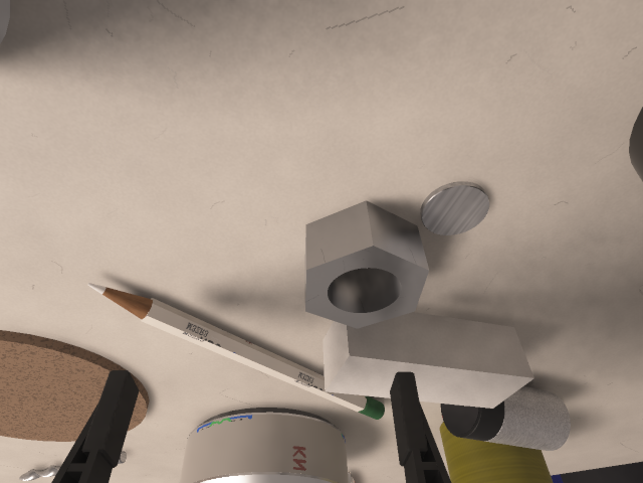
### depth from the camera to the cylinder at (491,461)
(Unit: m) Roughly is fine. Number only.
0.2

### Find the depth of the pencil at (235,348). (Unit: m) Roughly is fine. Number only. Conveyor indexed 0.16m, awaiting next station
0.16

